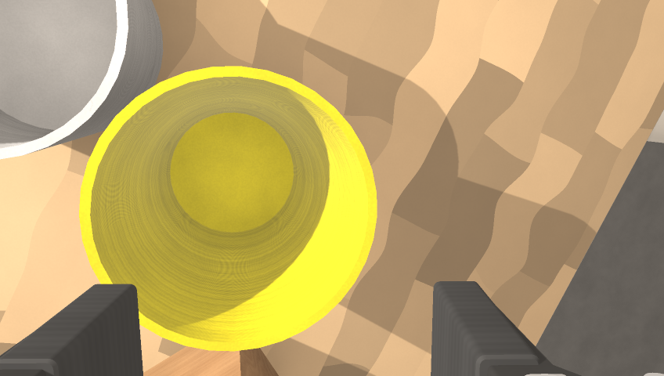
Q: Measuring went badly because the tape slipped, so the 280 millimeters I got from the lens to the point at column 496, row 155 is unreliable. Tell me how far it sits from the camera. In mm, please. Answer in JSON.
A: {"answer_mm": 267}
